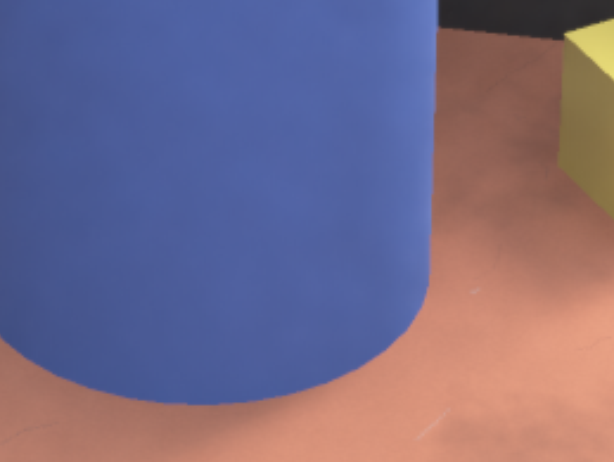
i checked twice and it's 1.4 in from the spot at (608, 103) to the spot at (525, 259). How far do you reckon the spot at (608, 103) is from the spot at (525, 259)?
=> 1.4 in
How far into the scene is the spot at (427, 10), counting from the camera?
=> 39.8 in
